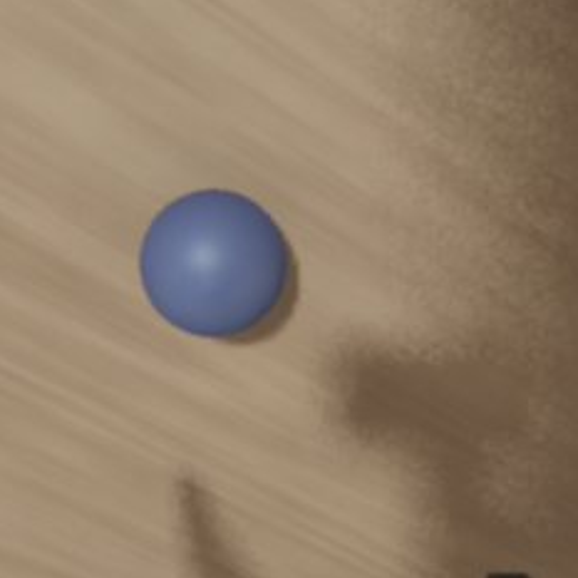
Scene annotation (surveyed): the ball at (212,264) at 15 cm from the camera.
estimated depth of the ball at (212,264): 15 cm
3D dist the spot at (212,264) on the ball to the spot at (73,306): 6.6 cm
